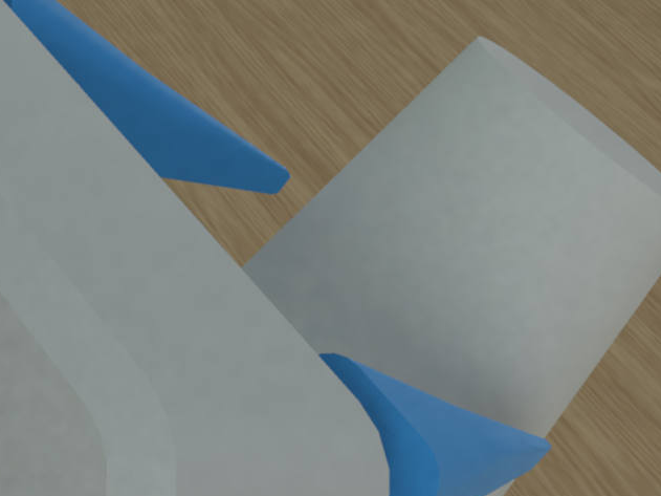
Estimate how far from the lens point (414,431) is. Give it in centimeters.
~20.4 centimetres
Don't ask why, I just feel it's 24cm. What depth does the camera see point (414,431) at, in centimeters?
~20.4 centimetres
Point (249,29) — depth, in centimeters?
~226.2 centimetres
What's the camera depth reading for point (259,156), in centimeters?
~32.7 centimetres
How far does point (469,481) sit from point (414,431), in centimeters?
~3.4 centimetres
